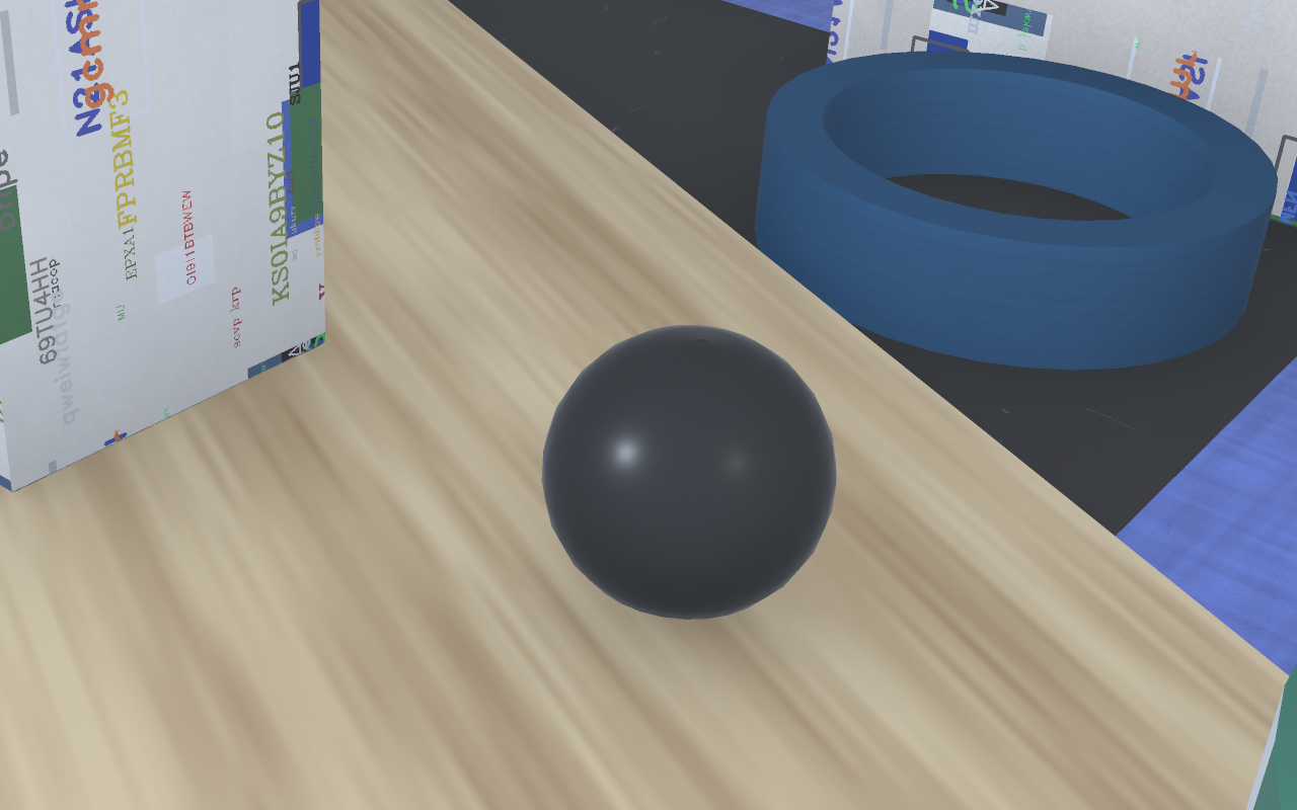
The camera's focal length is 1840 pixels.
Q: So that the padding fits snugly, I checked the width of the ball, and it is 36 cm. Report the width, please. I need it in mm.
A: It looks closer to 36 mm, so I'd double-check that 36 cm.
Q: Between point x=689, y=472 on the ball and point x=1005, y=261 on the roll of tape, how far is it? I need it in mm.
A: 121 mm
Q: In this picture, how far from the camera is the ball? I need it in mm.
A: The ball sits about 214 mm away.
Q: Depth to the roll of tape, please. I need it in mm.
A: That's 316 mm.
